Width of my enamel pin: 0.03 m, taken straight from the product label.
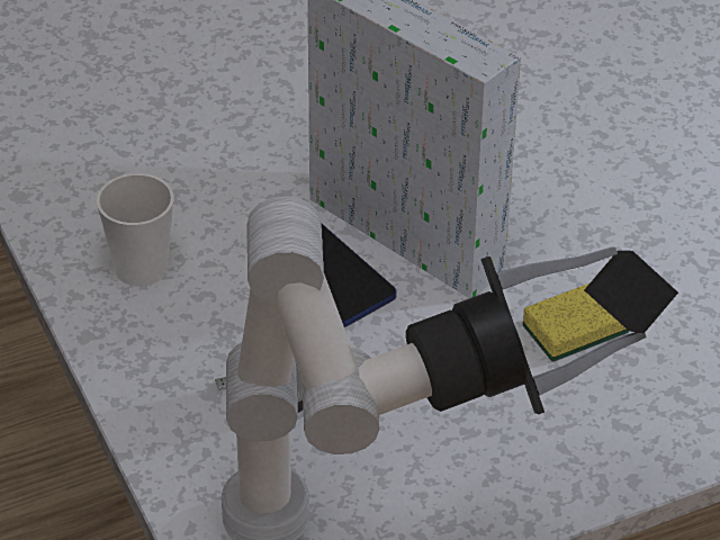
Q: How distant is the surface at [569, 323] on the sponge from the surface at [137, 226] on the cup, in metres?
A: 0.43
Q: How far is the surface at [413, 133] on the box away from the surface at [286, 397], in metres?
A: 0.38
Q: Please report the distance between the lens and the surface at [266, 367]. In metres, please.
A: 1.78
